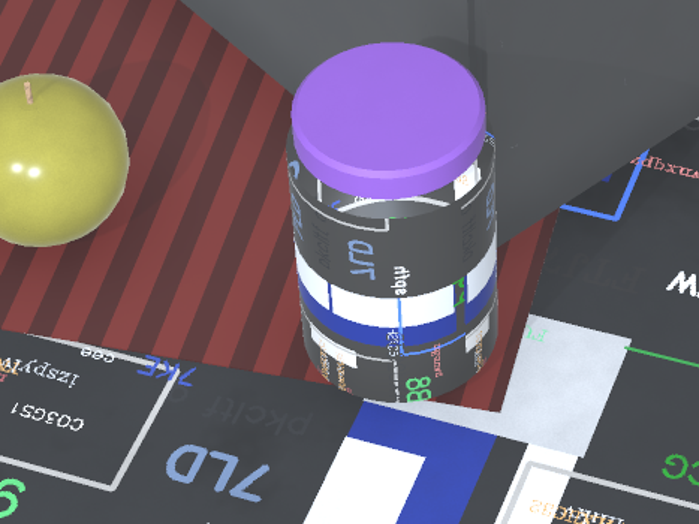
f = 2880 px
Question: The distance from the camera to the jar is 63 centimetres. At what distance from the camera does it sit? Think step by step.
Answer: Depth ≈ 63.0 cm (your figure)
So the depth is 63.0 cm.
